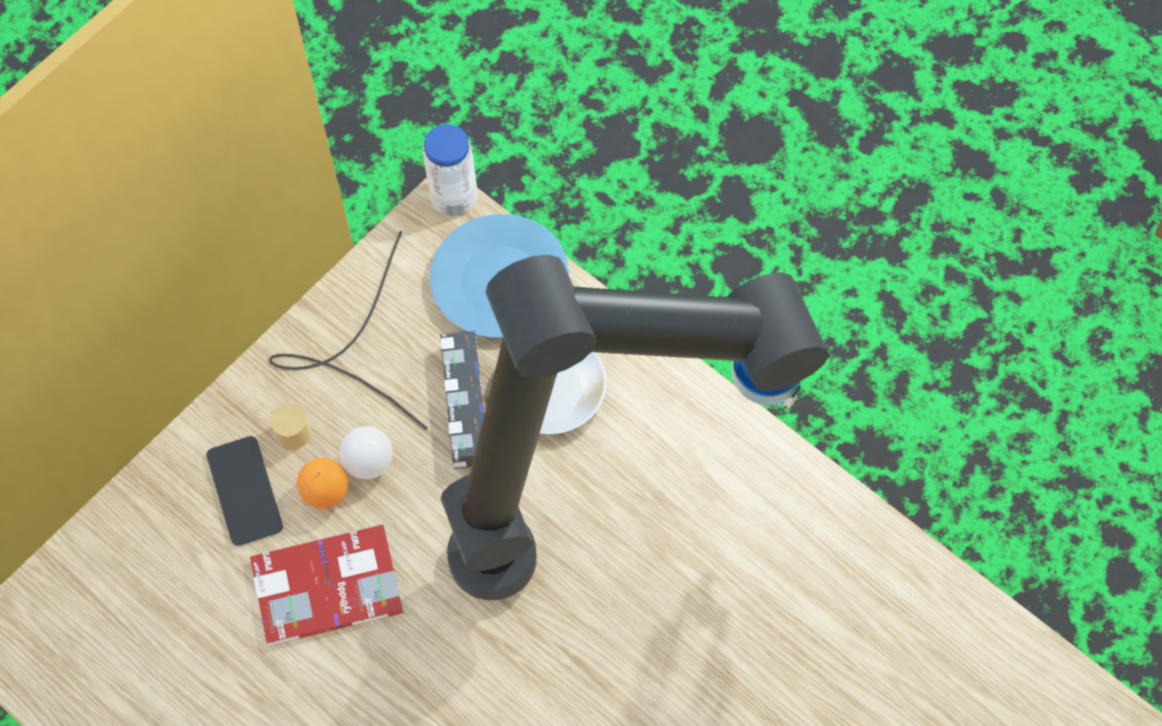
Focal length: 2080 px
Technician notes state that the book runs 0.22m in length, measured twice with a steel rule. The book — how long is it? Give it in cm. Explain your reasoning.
True size ≈ 22.0 cm (from the question)
Answer: 22.0 cm
